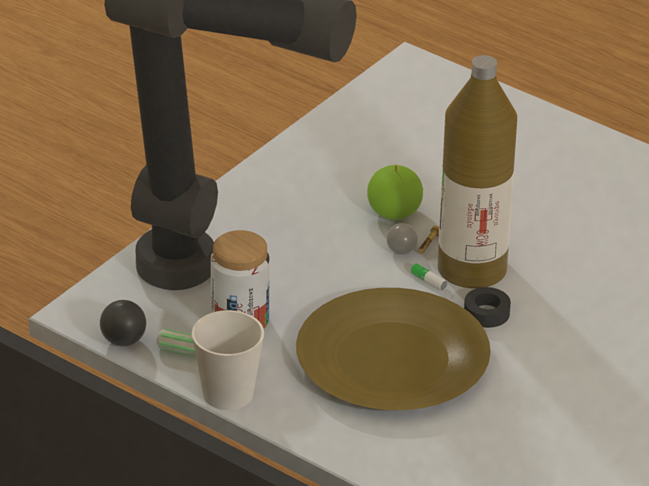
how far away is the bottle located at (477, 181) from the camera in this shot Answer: 3.62 m.
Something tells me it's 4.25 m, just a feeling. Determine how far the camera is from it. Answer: 3.62 m.
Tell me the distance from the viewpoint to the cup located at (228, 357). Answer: 3.46 m.
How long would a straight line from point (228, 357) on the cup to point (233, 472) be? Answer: 0.47 m.
